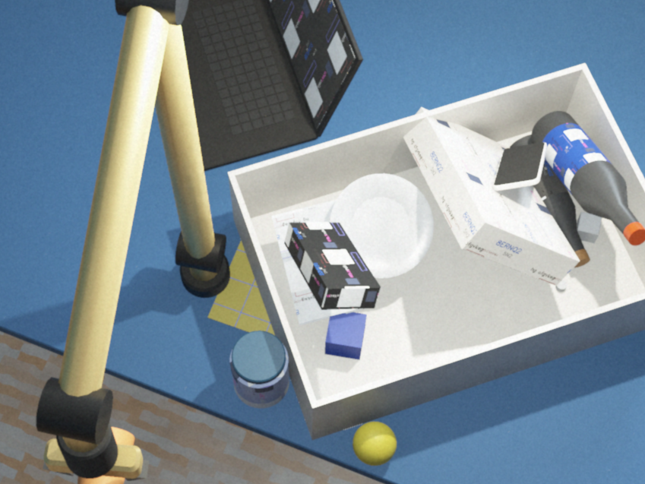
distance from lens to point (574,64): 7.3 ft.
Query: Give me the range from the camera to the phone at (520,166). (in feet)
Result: 6.4 ft
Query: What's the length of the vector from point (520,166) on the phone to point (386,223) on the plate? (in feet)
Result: 0.7 ft
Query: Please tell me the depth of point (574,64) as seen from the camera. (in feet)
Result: 7.3 ft
